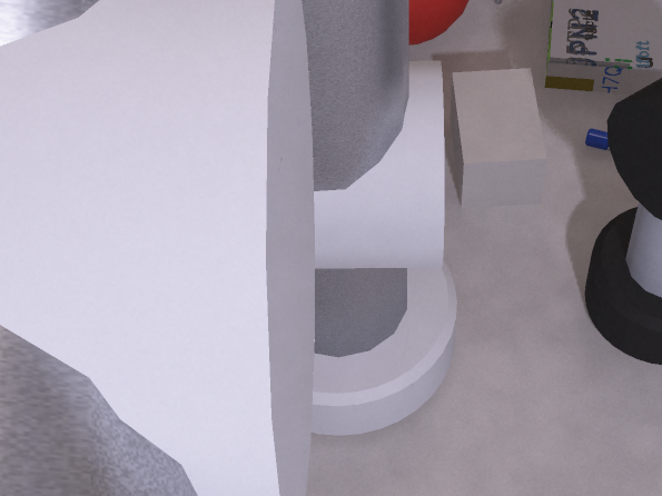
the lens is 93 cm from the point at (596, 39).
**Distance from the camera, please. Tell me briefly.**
Depth: 93 cm.

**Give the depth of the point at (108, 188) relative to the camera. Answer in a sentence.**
It's 19.1 cm away.

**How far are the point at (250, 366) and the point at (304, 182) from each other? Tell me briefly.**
8 cm

